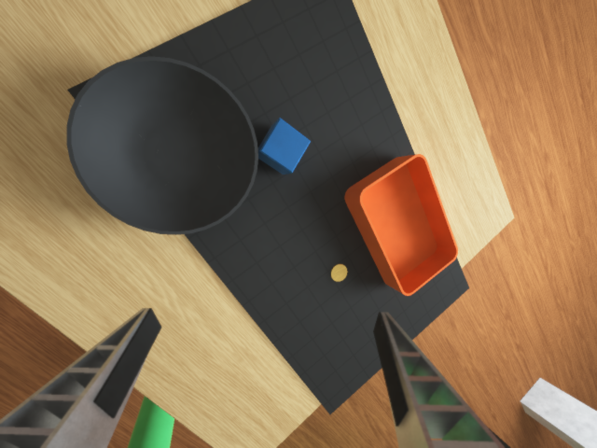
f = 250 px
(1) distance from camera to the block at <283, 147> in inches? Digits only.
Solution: 9.4
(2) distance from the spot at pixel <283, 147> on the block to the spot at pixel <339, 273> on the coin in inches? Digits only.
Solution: 6.9
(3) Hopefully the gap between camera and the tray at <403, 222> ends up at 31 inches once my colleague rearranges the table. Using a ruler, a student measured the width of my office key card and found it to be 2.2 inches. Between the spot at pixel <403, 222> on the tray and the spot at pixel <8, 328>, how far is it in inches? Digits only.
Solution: 55.9
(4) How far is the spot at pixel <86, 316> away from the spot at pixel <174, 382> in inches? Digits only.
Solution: 4.6
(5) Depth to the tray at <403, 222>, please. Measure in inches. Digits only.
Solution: 13.5
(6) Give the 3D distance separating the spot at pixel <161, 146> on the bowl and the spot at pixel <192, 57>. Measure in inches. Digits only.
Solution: 3.5
